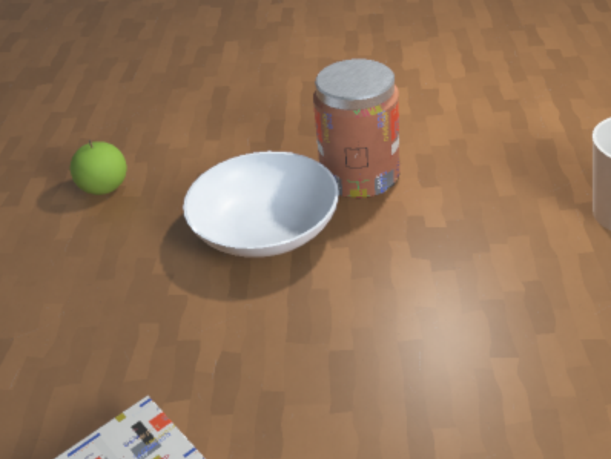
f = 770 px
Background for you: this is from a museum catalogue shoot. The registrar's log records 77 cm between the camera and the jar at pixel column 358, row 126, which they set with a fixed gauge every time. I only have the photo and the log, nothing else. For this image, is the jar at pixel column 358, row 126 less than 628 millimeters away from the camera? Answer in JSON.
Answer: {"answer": false}
